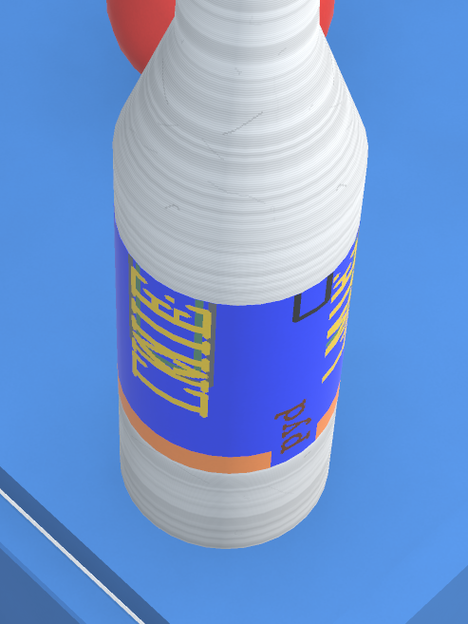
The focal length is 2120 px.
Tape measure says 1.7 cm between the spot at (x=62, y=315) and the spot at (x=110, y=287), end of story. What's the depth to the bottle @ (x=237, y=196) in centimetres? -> 44.7 cm
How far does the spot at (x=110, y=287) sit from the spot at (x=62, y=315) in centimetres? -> 1.7 cm
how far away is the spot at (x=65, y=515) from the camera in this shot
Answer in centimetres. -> 56.5 cm
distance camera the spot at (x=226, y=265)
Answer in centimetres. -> 46 cm
